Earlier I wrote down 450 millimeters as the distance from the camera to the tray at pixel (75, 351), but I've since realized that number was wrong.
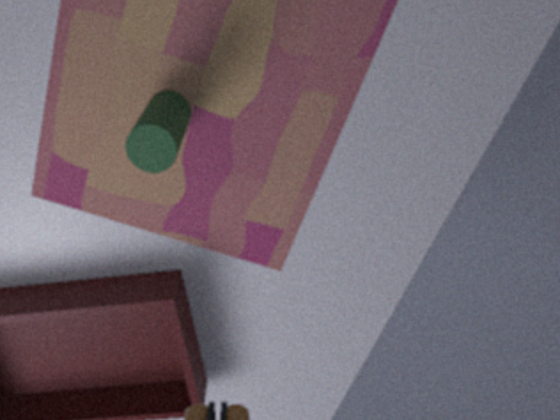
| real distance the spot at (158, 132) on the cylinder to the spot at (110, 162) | 113 millimeters. |
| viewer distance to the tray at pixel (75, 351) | 562 millimeters. |
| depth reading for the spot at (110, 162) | 477 millimeters. |
